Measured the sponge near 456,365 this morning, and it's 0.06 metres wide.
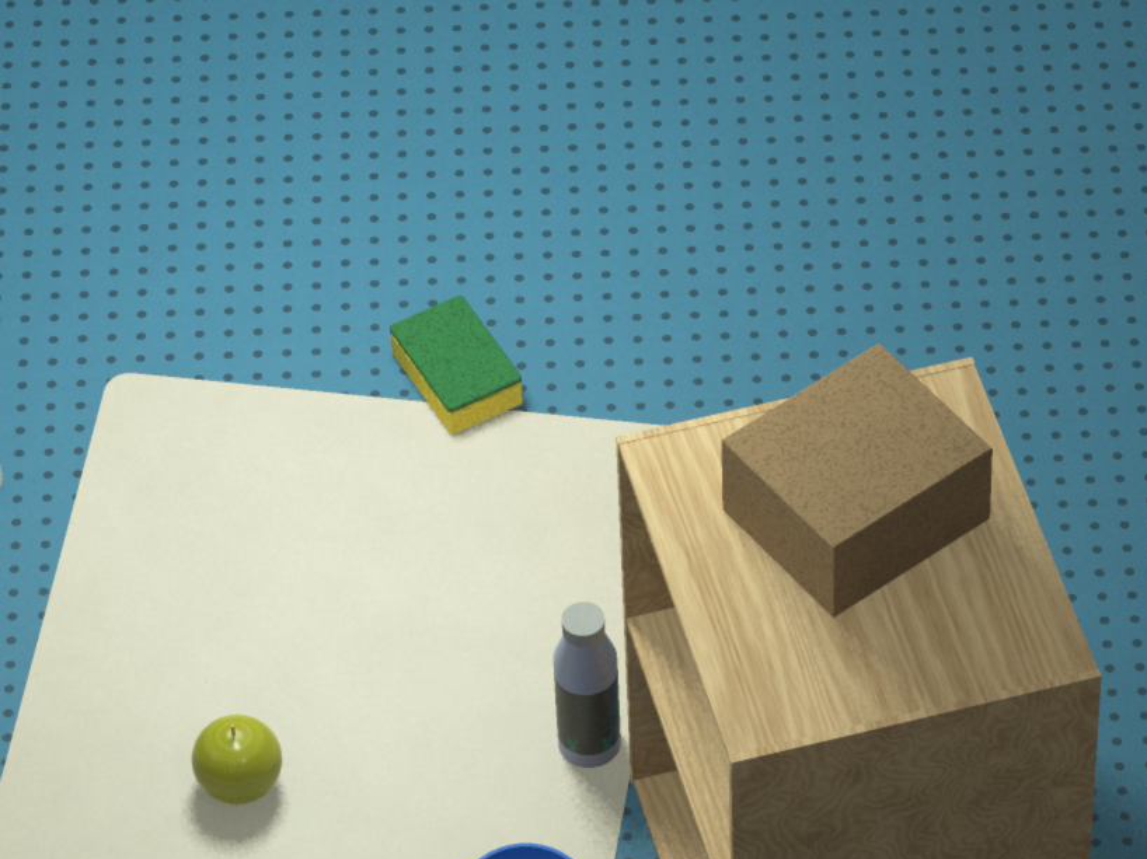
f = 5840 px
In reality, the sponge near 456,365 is 0.06 metres wide.
